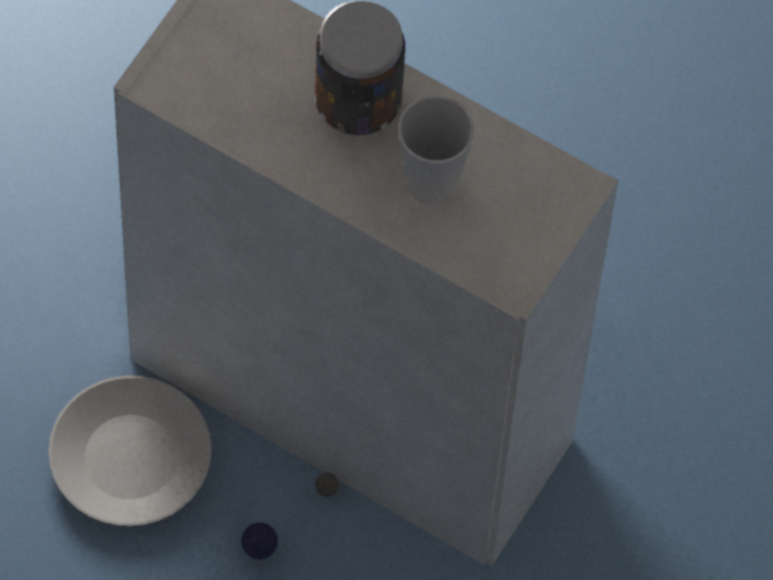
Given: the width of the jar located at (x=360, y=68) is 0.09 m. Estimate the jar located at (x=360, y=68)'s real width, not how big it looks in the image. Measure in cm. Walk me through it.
Physical span ≈ 9.0 cm (as stated)
So the width is 9.0 cm.
